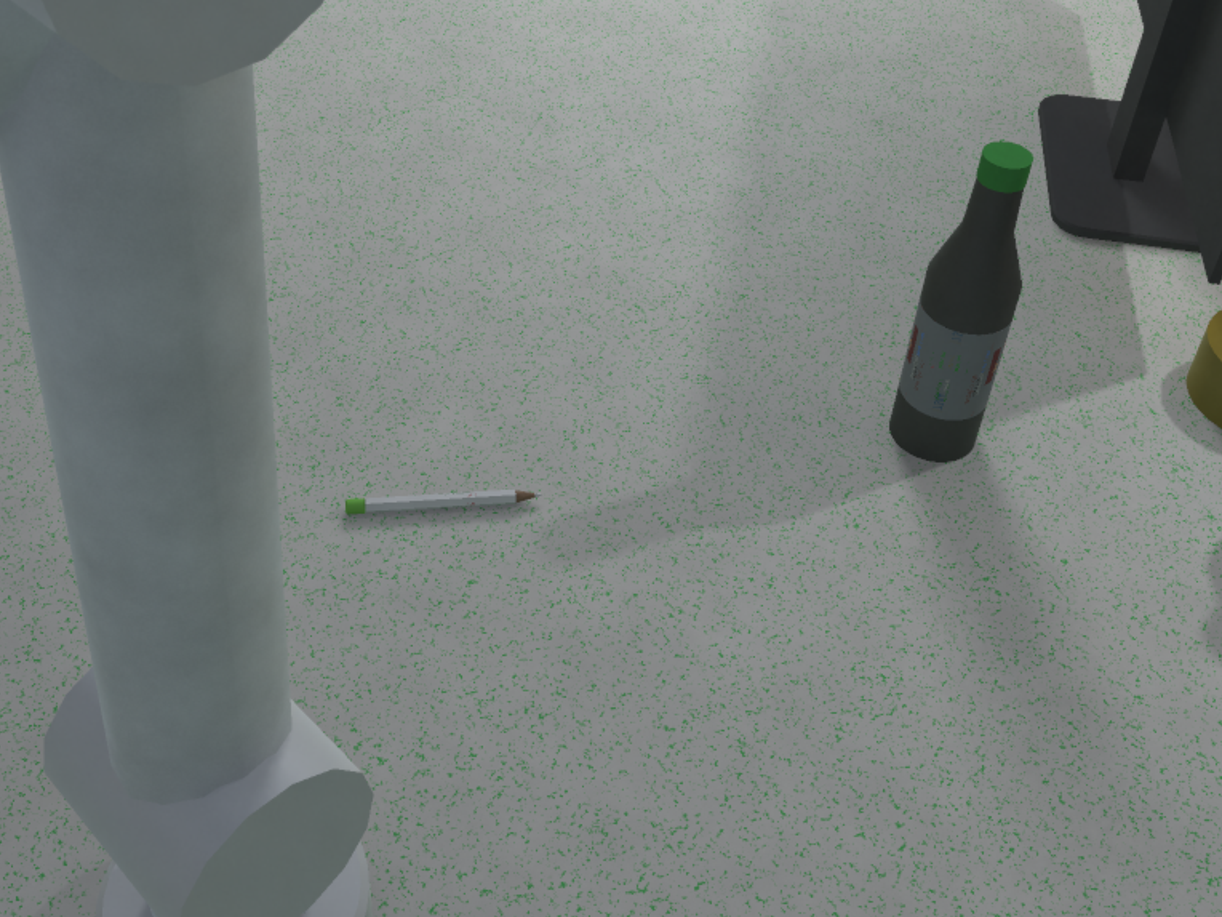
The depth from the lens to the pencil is 94.2 cm.
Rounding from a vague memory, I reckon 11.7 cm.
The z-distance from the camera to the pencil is 94.2 cm.
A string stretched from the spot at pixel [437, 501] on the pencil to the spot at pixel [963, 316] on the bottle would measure 35.6 cm.
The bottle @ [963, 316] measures 5.8 cm across.
